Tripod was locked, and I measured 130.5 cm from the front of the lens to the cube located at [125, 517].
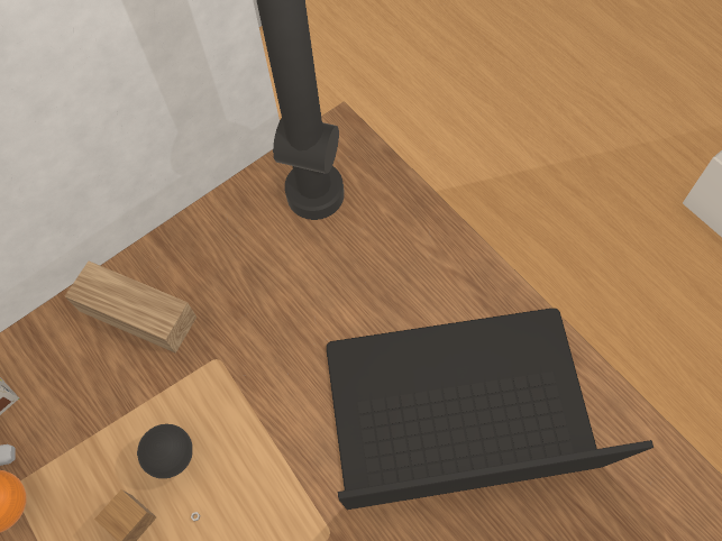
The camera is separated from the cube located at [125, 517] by 130.5 cm.
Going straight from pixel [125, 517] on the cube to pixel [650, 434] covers 92.4 cm.
